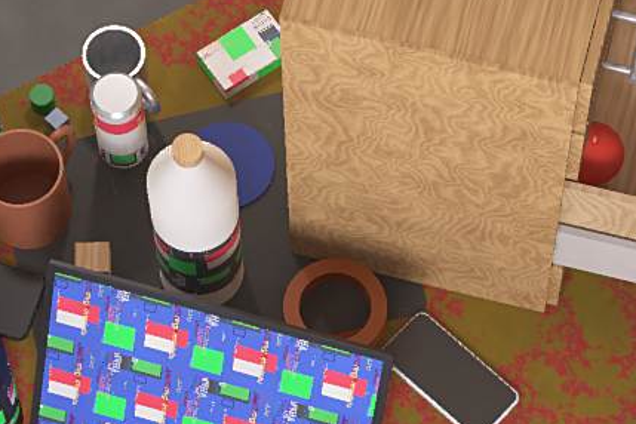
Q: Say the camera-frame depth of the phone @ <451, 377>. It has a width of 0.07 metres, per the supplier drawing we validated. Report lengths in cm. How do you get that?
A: True size ≈ 7.0 cm, as given
Edge pixels: (428, 399), (471, 351)
Size in pixels = √((471 − 428)² + (399 − 351)²) = 64 px
Focal length ≈ 3130 px
Depth = focal length × true size / size in pixels = 3130 × 7.0 / 64 = 342.3 cm
